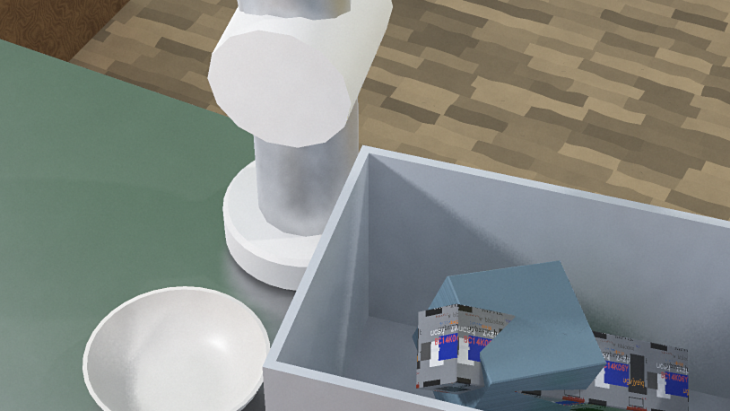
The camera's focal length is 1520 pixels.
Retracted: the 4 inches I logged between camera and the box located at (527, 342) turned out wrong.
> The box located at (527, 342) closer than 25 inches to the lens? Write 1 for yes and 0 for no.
0
